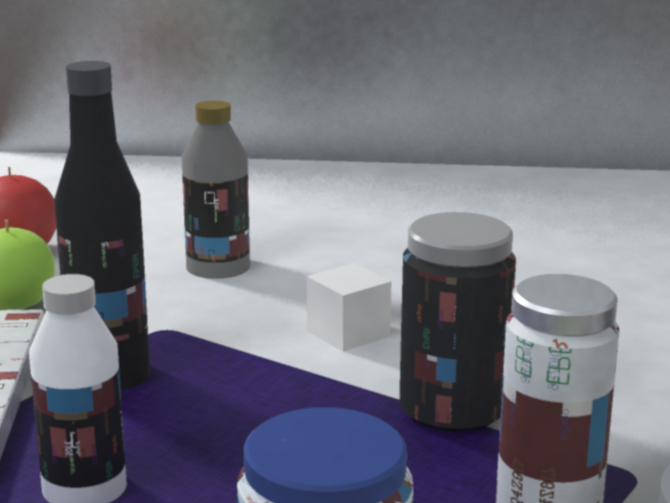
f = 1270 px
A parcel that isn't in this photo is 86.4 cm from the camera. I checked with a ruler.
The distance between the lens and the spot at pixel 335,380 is 92.3 cm.
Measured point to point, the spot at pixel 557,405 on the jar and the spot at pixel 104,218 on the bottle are 33.6 cm apart.
